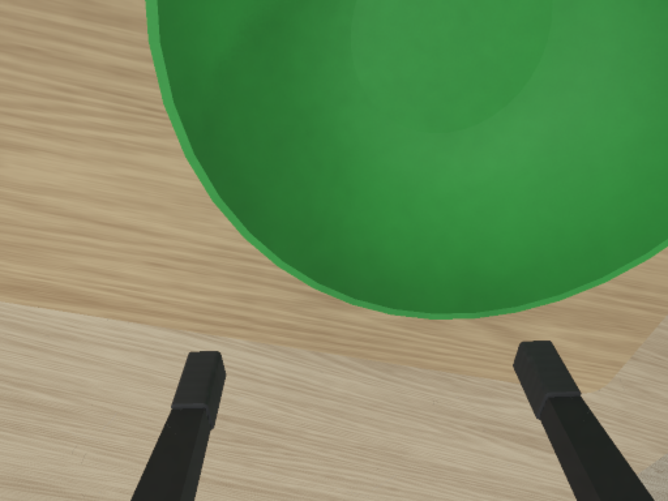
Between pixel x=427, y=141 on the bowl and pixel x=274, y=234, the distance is 0.078 m.
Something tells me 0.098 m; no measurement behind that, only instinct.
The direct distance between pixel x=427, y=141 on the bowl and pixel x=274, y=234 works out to 0.078 m.
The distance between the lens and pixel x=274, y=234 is 0.154 m.
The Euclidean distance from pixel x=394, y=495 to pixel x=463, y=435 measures 0.091 m.
